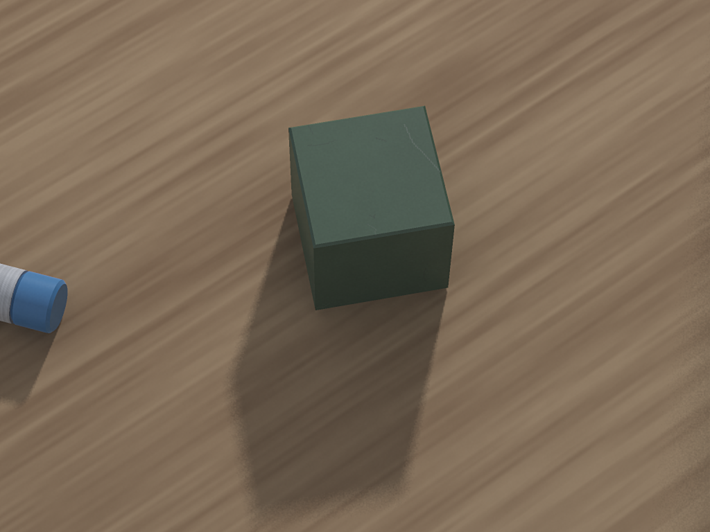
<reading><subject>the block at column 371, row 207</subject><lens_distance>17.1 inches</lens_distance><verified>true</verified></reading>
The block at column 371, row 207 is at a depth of 17.1 inches.
